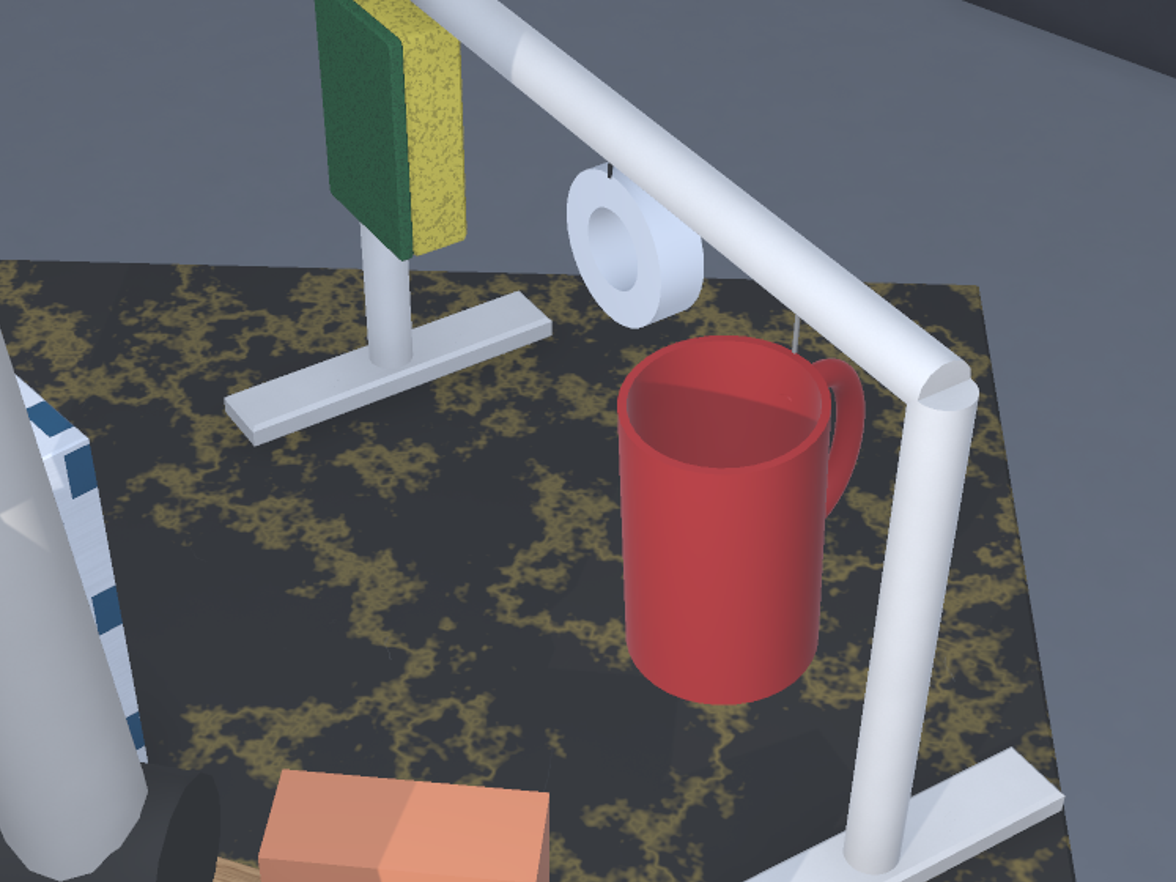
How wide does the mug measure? 66 mm
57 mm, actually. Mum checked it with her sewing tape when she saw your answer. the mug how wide 57 mm
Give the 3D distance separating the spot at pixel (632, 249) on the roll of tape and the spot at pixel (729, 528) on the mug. 146 mm
